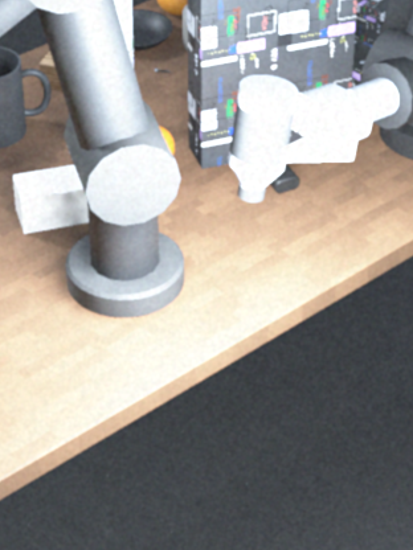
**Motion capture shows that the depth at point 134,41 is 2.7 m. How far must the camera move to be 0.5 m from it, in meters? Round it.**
2.2 m

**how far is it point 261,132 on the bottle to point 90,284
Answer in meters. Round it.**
0.3 m

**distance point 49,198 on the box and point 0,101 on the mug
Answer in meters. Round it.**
0.2 m

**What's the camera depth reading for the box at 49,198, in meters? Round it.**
2.3 m

